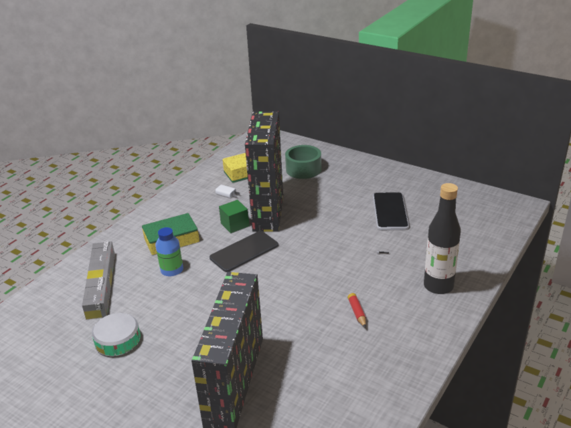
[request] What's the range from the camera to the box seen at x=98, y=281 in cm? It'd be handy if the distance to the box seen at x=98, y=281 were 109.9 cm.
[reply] approximately 136.5 cm
